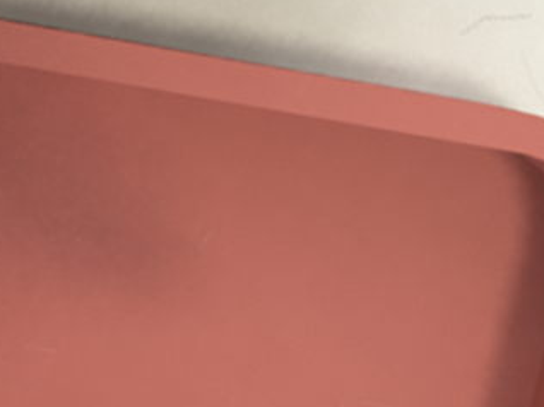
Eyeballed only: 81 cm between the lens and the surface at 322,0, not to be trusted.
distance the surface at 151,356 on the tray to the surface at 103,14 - 7.8 cm
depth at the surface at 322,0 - 23.3 cm
